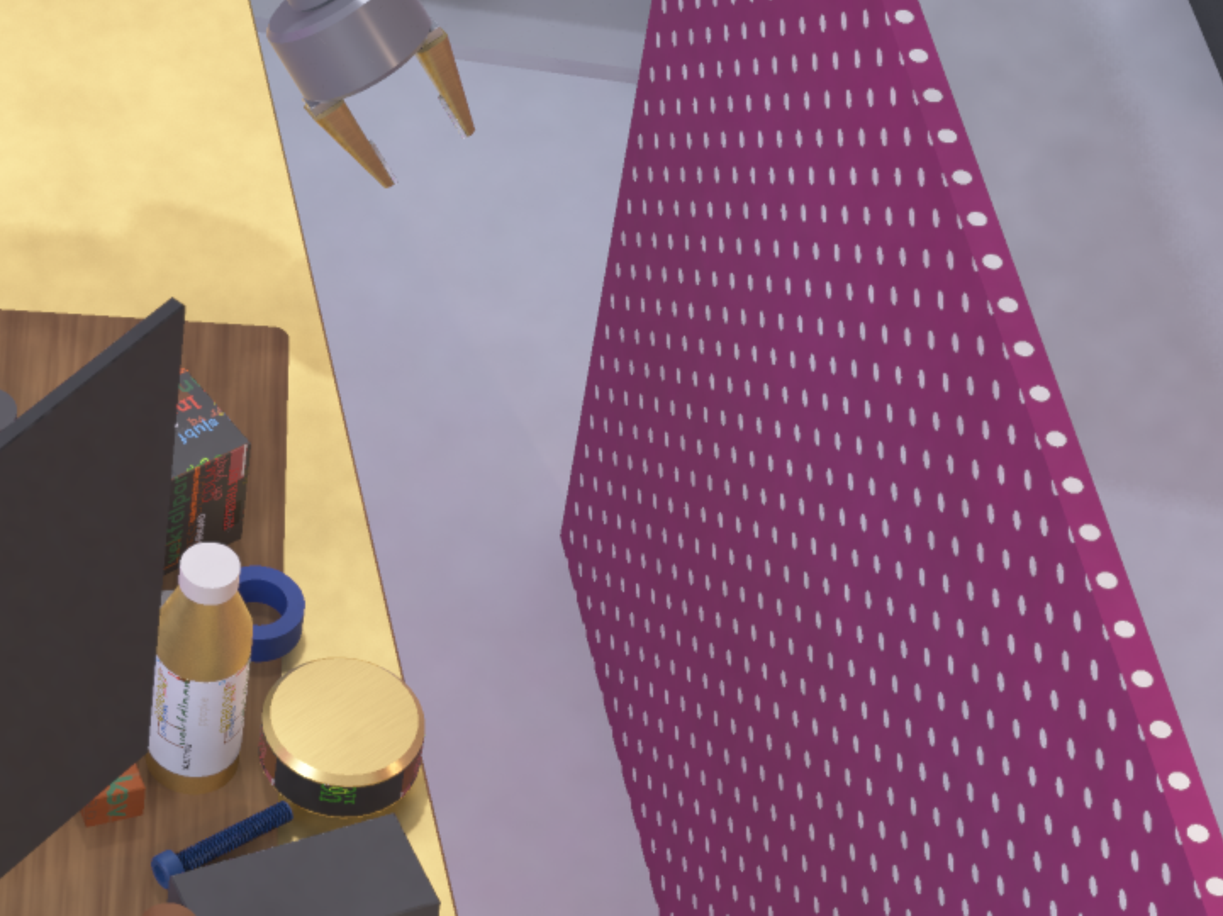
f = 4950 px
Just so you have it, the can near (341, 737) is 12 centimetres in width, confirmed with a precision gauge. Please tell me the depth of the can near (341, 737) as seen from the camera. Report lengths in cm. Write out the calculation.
Actual size ≈ 12.0 cm (given)
Edges: (262, 728), (420, 746)
Apparent size = √((420 - 262)² + (746 - 728)²) = 159 px
Depth = focal length · actual size / apparent size = 4950 · 12.0 / 159 = 373.6 cm
